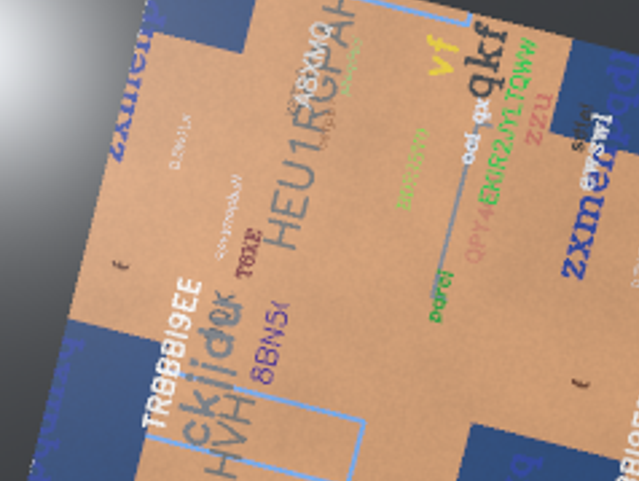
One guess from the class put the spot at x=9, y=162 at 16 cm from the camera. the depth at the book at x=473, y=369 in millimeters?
150

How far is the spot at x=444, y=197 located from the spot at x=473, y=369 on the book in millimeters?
27

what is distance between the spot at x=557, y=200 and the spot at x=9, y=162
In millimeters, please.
94

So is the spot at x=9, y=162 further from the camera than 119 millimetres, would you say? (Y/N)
Y

